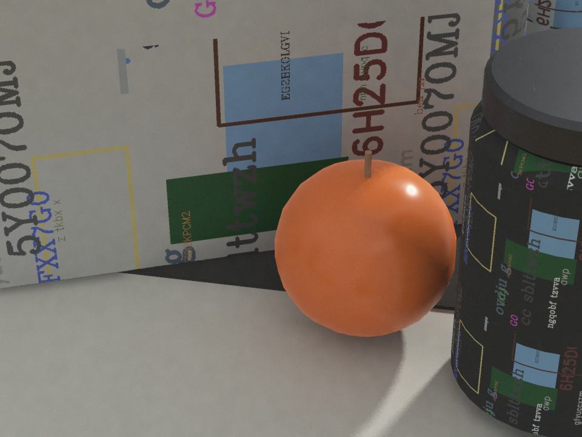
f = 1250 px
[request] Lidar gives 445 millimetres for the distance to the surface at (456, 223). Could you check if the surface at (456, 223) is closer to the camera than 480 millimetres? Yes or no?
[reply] Yes
